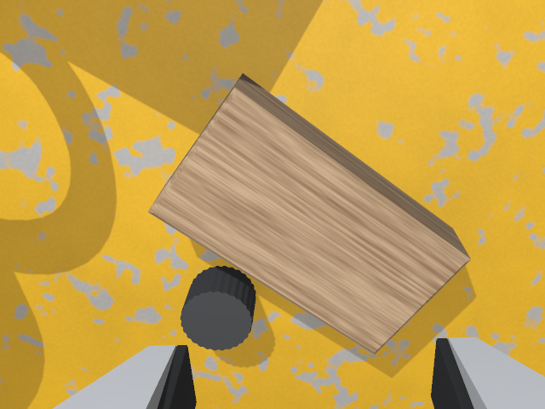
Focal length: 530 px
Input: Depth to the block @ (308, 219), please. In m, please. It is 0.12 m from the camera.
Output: 0.12 m
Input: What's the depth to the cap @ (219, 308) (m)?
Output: 0.139 m
